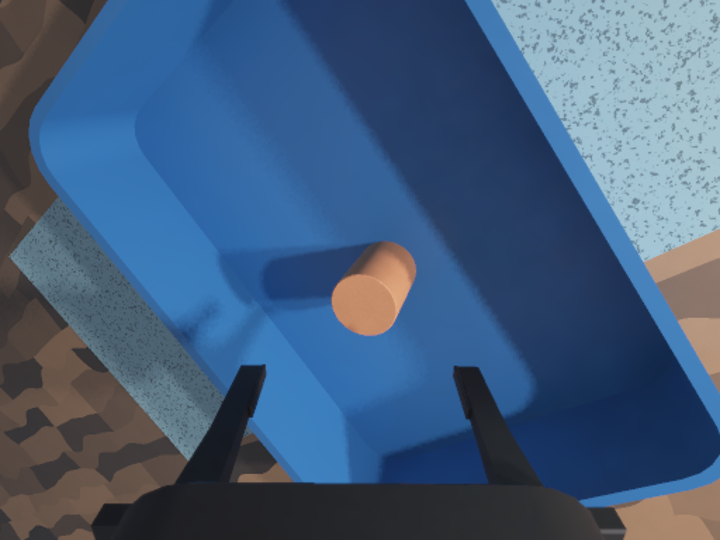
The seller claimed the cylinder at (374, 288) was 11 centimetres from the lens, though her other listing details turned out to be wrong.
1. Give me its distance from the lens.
20.1 centimetres
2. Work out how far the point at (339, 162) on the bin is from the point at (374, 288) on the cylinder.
7.2 centimetres
